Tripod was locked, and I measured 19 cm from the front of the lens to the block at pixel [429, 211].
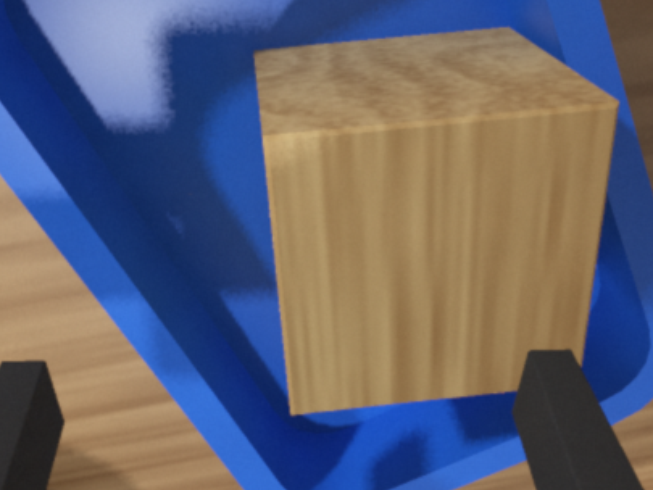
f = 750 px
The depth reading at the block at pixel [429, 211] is 19 cm.
